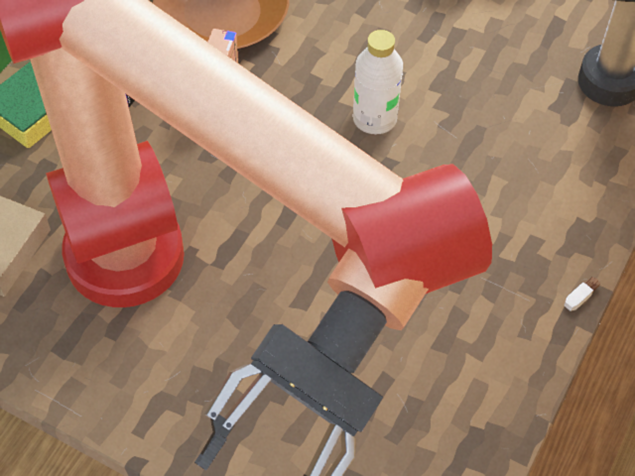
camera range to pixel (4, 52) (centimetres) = 165.6
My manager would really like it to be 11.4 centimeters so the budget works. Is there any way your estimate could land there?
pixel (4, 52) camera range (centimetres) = 165.6
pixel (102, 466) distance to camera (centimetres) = 198.7
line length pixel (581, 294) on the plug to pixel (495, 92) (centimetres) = 30.3
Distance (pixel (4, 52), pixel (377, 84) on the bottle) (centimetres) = 62.2
